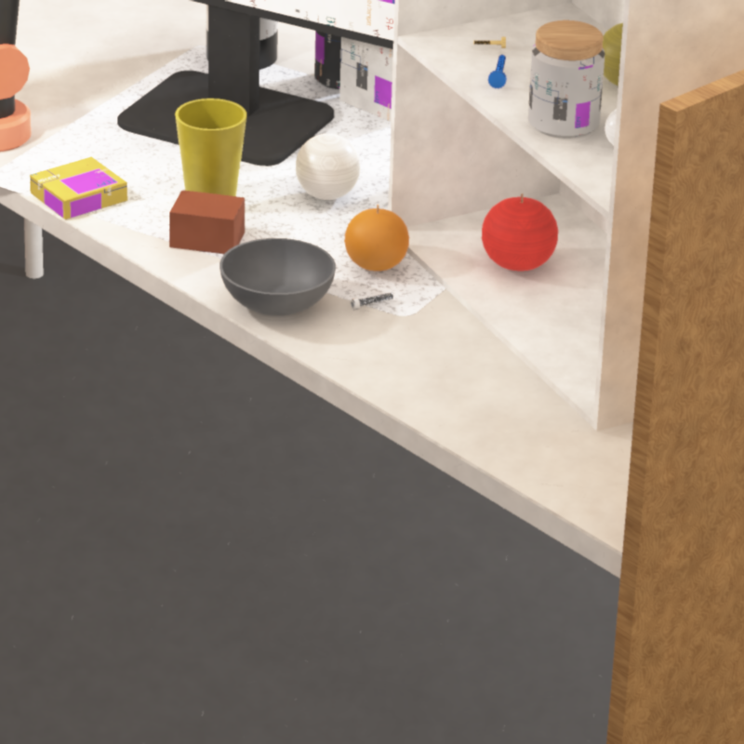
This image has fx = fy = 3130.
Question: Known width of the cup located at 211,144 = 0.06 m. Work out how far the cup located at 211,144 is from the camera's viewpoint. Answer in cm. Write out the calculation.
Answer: True size ≈ 6.0 cm (given)
Opposite edges: (179, 142), (241, 149)
Size in the image = sqrt((241 - 179)^2 + (149 - 142)^2) = 62 px
Distance = focal length * true size / size in the image = 3130 * 6.0 / 62 = 302.9 cm
